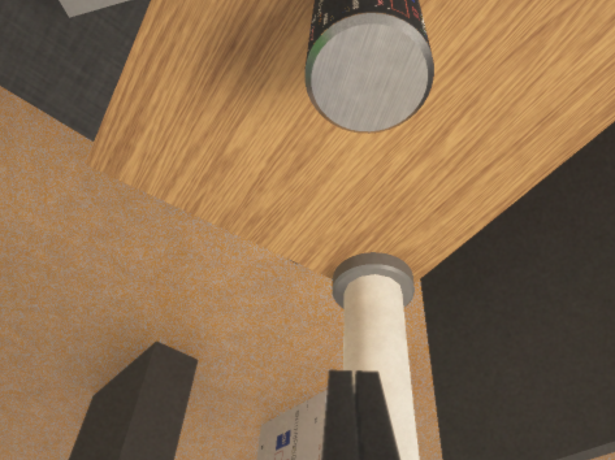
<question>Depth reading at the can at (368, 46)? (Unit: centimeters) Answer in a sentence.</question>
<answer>The can at (368, 46) has a depth from the camera of 28.3 centimetres.</answer>
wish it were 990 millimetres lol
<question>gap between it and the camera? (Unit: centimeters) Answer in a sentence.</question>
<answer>Along the camera's viewing axis, the can at (368, 46) is 28.3 centimetres out.</answer>
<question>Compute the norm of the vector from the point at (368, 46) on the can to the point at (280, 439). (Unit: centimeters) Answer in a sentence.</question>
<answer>A string stretched from the point at (368, 46) on the can to the point at (280, 439) would measure 197.9 centimetres.</answer>
